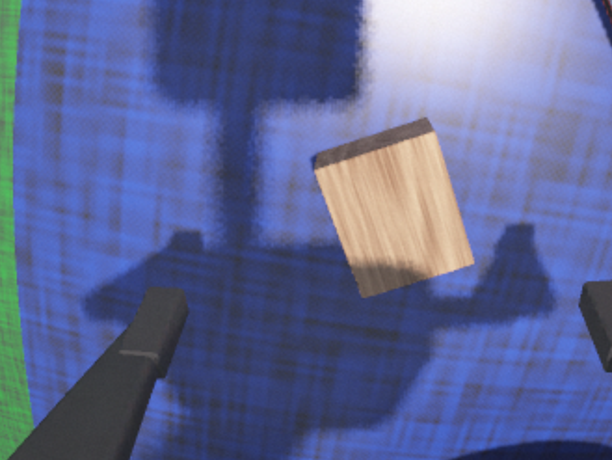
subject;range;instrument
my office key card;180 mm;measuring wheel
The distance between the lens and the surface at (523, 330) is 199 mm.
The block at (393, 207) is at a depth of 165 mm.
